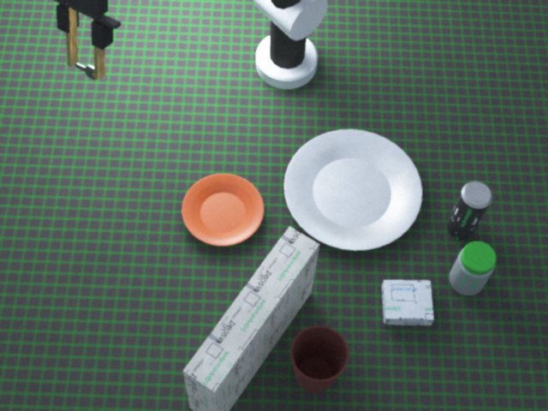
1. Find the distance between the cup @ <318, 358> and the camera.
1.5 metres
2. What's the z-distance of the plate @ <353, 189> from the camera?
1.7 metres
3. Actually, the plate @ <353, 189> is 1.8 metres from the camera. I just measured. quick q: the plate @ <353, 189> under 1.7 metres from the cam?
no
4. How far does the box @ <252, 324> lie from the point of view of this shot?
1.4 metres
